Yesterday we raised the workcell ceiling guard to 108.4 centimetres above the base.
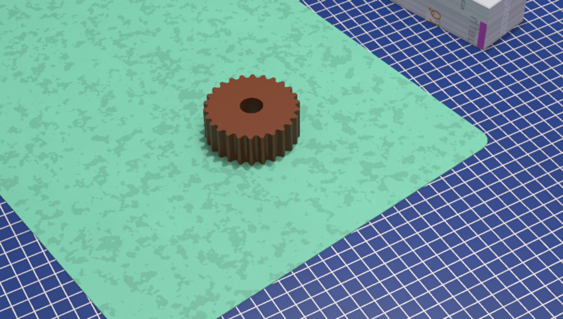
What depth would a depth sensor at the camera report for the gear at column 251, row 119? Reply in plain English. The gear at column 251, row 119 has a depth from the camera of 65.6 centimetres.
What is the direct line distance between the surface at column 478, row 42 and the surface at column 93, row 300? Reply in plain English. The straight-line distance between the surface at column 478, row 42 and the surface at column 93, row 300 is 32.6 centimetres.
